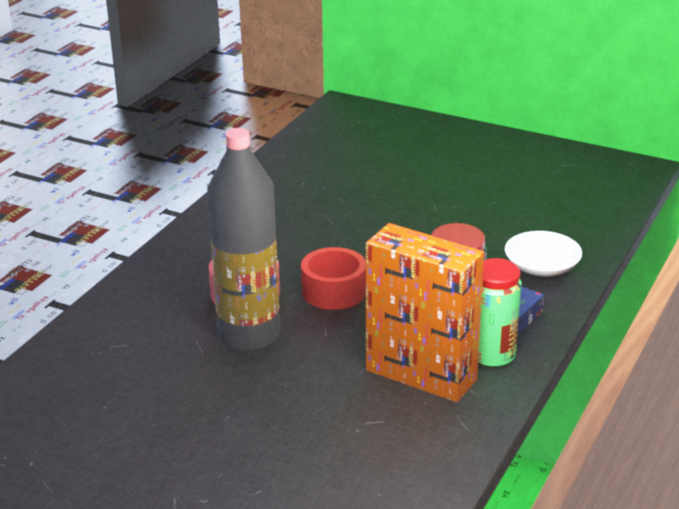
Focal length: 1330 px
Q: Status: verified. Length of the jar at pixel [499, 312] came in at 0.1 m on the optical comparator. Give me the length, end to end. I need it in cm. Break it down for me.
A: Actual span ≈ 10.0 cm (given)
No estimate is needed, so the answer is 10.0 cm.
